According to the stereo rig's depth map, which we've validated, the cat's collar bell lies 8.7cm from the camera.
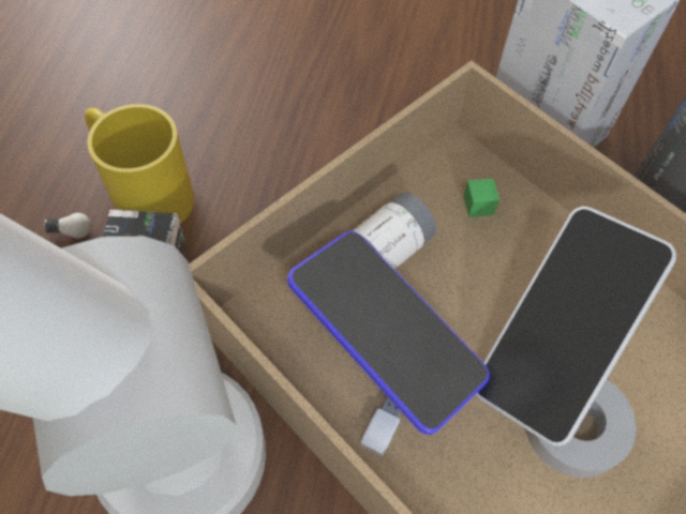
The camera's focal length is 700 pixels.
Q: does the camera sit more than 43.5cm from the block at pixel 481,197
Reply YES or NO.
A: YES
